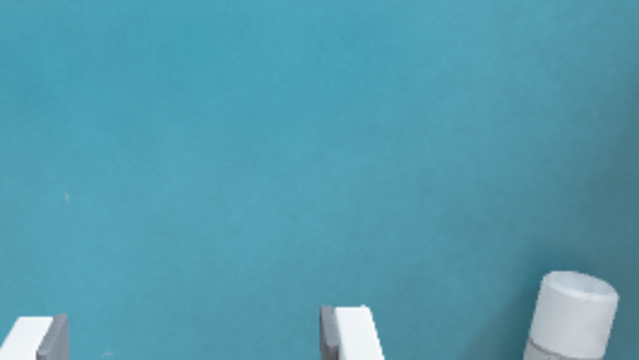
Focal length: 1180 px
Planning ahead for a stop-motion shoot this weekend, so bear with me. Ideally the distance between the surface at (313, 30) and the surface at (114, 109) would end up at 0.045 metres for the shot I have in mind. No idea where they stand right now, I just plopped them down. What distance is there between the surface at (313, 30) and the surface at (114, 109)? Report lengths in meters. 0.039m
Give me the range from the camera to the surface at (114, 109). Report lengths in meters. 0.213m
